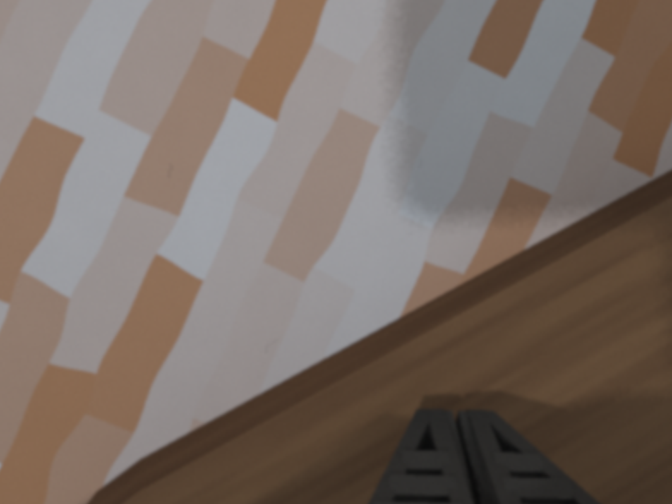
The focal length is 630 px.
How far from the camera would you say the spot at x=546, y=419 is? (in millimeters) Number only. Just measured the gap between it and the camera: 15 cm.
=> 150
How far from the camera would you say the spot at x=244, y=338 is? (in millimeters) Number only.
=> 129
